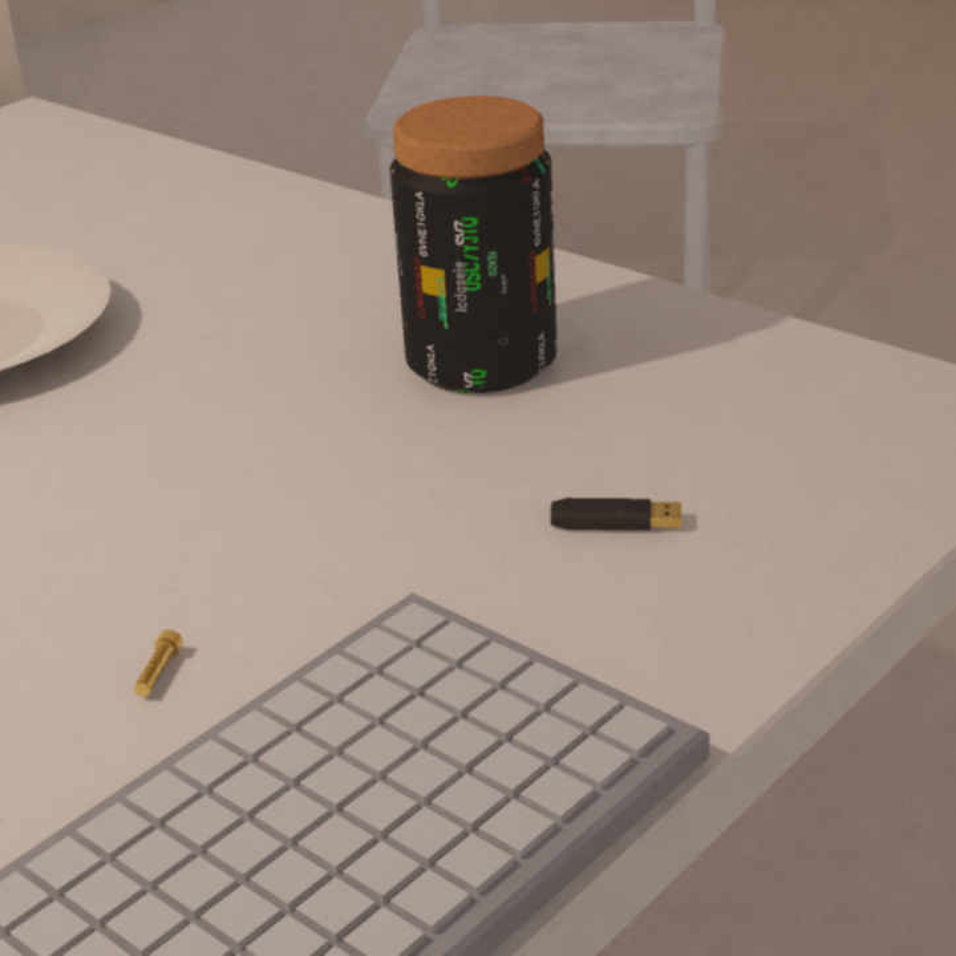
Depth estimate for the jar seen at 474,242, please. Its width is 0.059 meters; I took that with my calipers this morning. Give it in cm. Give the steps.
Actual size = 5.9 cm (your figure)
Opposite edges: (396, 250), (552, 238)
Size in pixels = sqrt((552 - 396)^2 + (250 - 238)^2) = 156 px
Focal length: about 1760 px
Distance from the camera = focal length * actual size / size in pixels = 1760 * 5.9 / 156 = 66.6 cm
